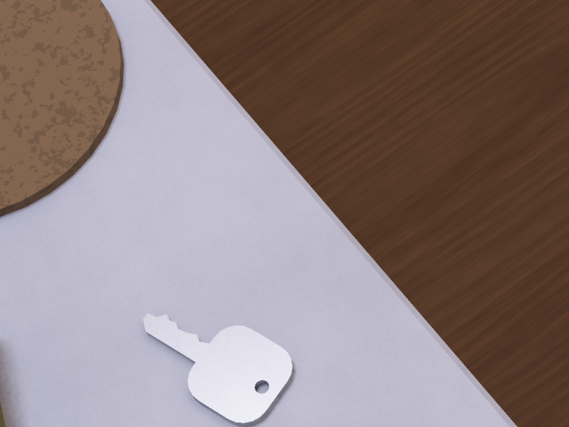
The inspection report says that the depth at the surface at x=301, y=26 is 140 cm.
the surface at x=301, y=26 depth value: 140 cm
